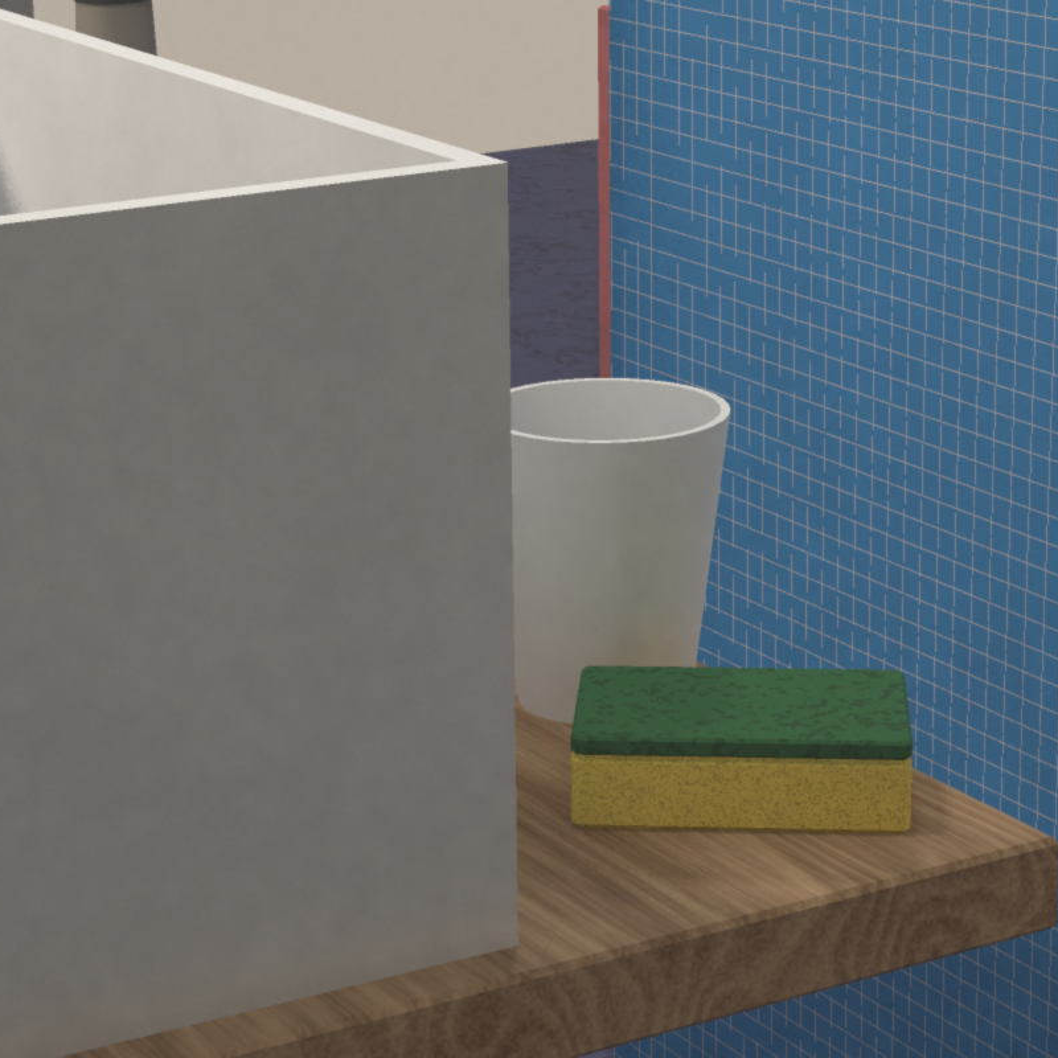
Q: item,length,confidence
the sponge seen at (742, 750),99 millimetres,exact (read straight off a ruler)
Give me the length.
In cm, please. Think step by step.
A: Actual size ≈ 9.9 cm (your figure)
No estimate is needed, so the answer is 9.9 cm.
